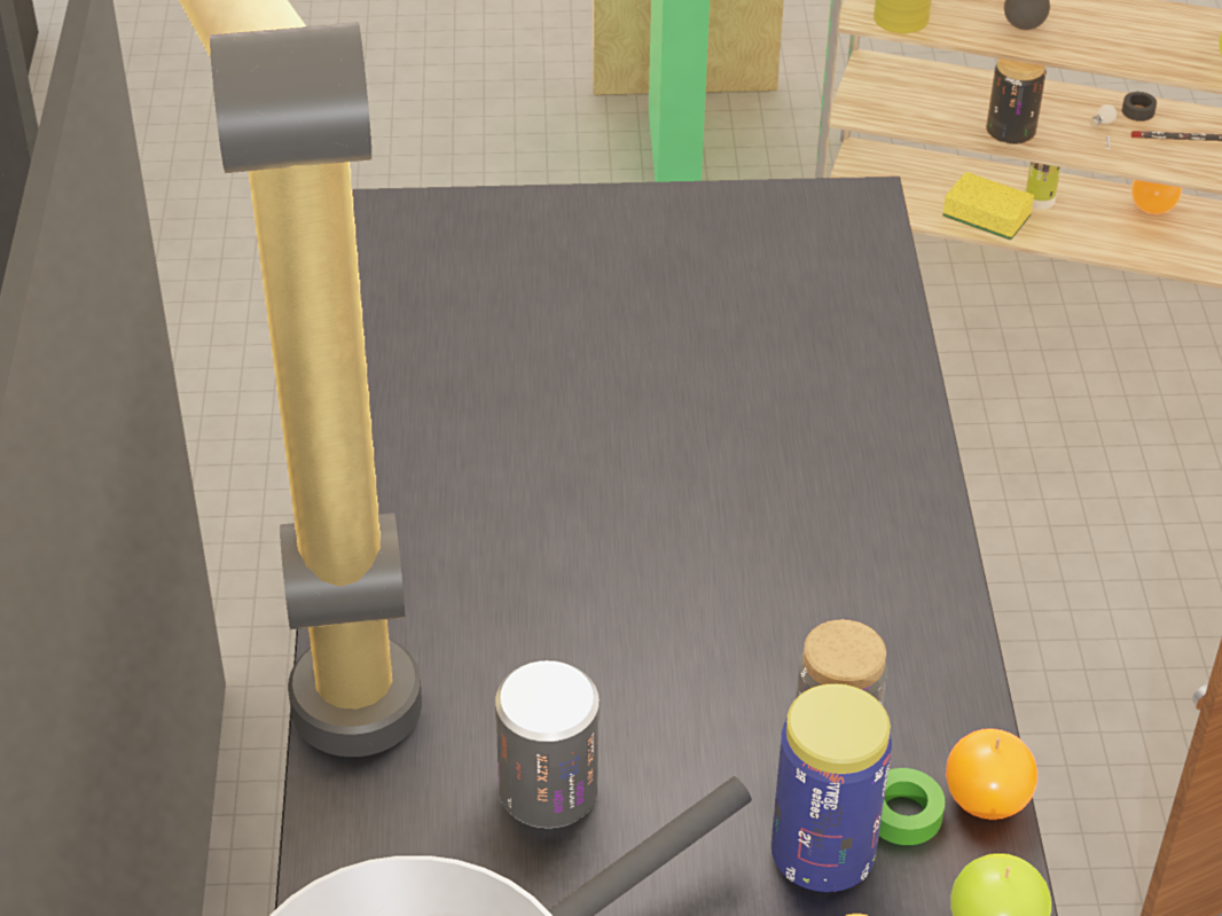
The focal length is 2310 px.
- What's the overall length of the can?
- 0.12 m.
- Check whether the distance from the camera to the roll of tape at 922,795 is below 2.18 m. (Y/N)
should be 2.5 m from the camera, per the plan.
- Y.
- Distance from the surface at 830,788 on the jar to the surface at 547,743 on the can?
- 0.2 m.
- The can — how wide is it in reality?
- 0.07 m.
